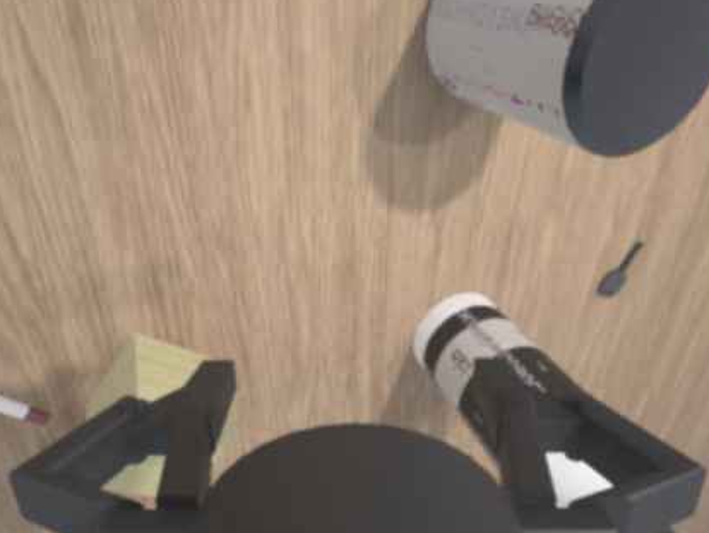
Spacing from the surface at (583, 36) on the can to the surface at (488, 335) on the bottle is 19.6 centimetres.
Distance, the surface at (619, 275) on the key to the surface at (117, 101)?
It comes to 37.6 centimetres.
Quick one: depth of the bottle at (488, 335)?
It's 33 centimetres away.
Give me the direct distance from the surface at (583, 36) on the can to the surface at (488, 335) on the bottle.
That's given as 19.6 centimetres.
